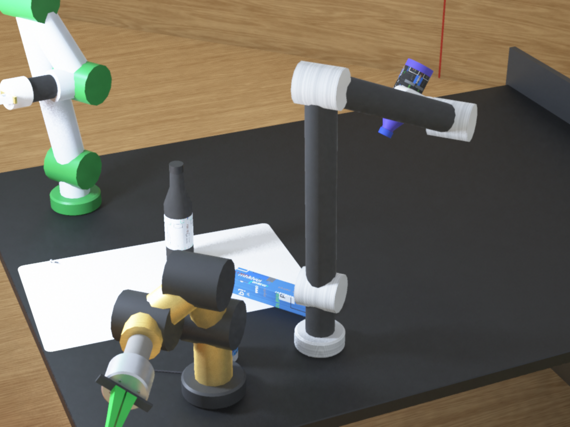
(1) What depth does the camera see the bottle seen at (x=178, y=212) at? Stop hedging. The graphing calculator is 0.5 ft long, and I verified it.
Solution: about 8 ft
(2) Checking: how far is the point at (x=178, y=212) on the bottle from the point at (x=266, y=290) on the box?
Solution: about 0.8 ft
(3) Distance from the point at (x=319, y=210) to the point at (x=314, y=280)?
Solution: about 0.5 ft
